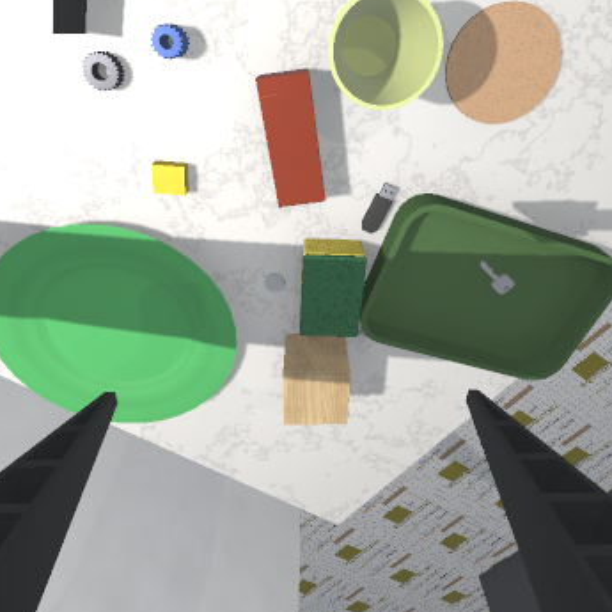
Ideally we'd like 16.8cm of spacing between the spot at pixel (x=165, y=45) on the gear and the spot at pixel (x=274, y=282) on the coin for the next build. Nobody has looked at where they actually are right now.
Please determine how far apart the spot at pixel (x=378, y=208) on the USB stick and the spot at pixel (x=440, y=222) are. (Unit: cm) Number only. 6.2
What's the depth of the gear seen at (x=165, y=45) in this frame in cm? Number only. 30.1
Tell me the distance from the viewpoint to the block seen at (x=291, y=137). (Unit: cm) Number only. 31.7
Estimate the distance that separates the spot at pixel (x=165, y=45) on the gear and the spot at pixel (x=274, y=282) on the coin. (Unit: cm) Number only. 22.6
